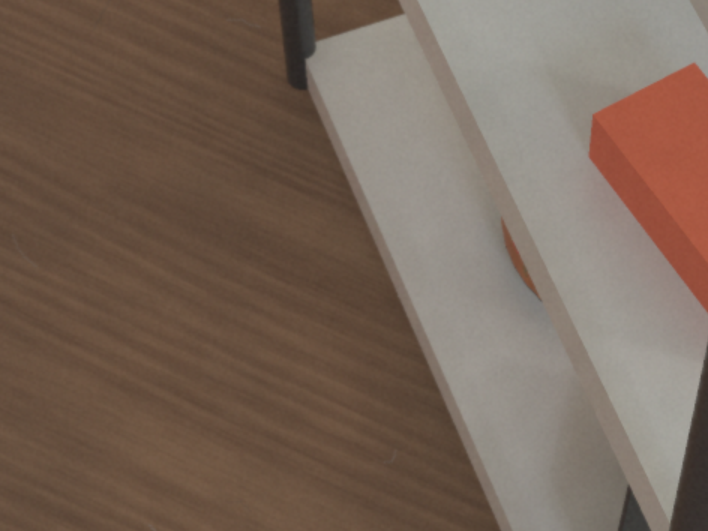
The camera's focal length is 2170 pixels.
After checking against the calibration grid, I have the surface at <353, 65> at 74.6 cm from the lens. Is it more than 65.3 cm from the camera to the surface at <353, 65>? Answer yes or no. Yes
